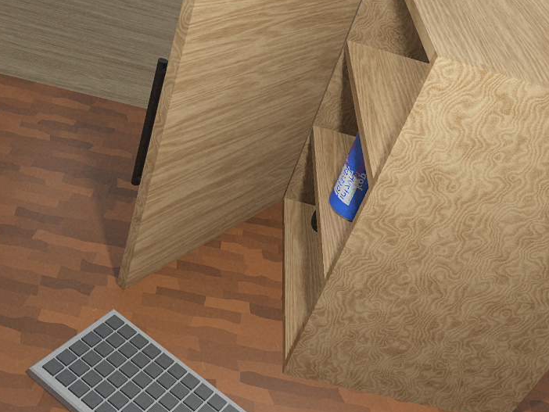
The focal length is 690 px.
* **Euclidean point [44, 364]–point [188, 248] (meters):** 0.277
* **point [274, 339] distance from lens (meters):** 0.872
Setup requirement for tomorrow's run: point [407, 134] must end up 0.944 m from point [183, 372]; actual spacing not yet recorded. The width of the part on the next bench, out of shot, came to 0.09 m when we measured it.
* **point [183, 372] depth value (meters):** 0.765
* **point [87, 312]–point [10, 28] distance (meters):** 2.667
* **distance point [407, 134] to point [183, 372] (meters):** 0.359
